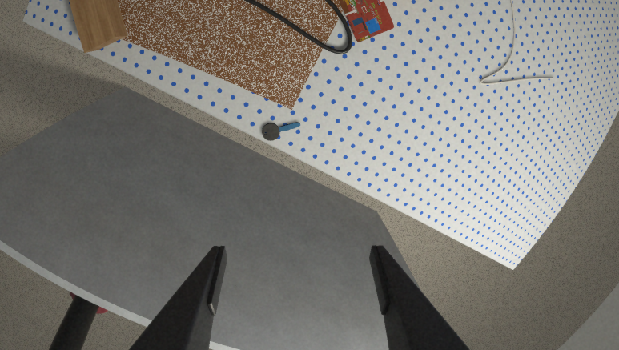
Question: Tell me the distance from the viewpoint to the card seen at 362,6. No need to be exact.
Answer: 0.34 meters

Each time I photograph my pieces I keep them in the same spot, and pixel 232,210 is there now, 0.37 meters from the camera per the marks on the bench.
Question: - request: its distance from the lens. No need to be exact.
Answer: 0.37 meters

